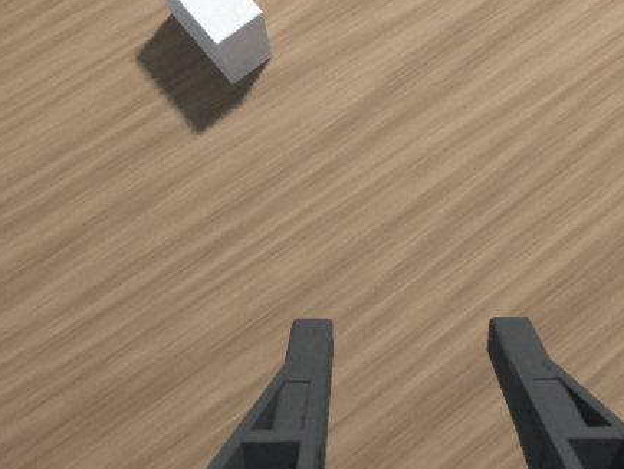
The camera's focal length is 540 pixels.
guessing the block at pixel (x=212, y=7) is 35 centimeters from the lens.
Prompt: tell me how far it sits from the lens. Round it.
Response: 34 centimeters

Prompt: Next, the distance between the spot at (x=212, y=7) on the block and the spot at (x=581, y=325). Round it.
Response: 31 centimeters

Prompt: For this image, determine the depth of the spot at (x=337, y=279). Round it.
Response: 36 centimeters

